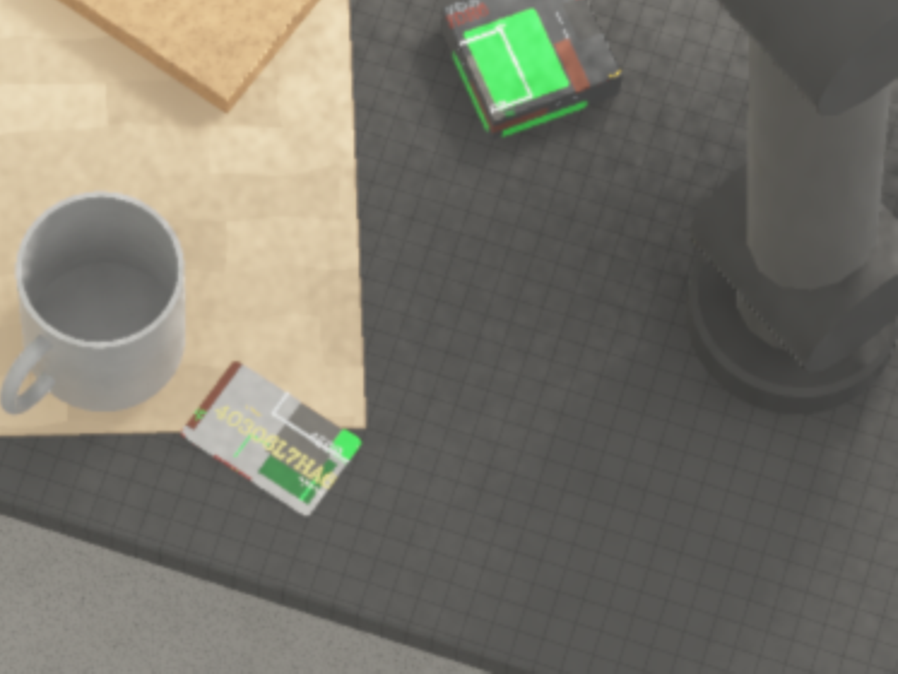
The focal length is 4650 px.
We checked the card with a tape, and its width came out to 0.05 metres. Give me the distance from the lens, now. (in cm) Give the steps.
Physical size ≈ 5.0 cm (as stated)
Edge pixels: (246, 474), (295, 400)
Size in the image = sqrt((295 - 246)^2 + (474 - 400)^2) = 89 px
Depth = focal length * physical size / size in the image = 4650 * 5.0 / 89 = 261.2 cm
